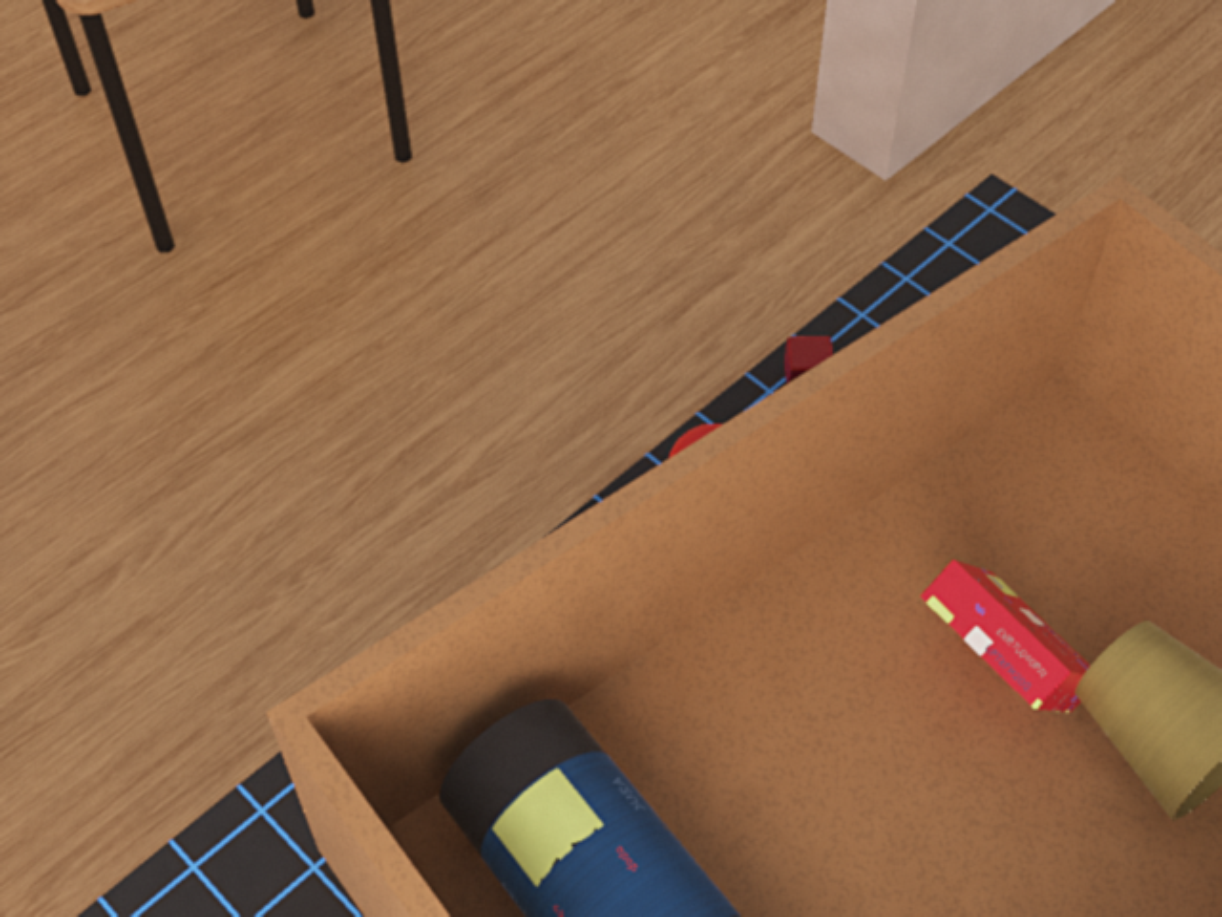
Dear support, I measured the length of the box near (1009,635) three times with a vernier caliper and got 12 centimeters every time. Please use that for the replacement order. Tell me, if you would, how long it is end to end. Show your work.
Real span = 12.0 cm, as given
Answer: 12.0 cm
